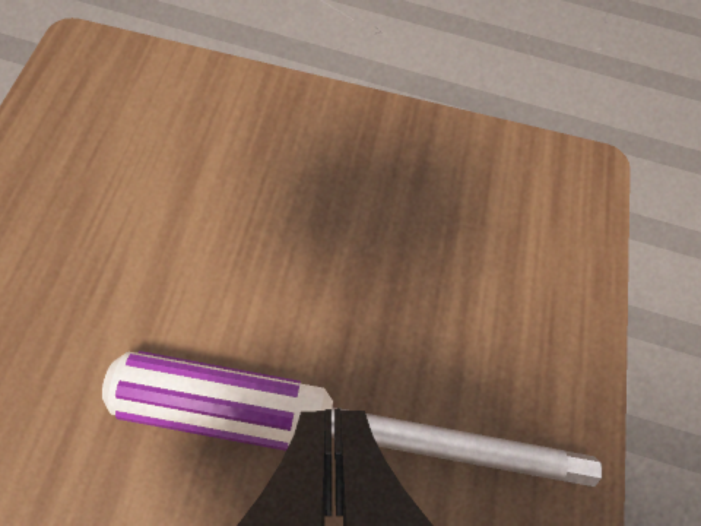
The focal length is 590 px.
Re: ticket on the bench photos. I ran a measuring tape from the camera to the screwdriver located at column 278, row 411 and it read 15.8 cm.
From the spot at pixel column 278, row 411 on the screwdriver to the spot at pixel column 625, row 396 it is 11.2 cm.
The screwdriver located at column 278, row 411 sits 15.8 cm from the camera.
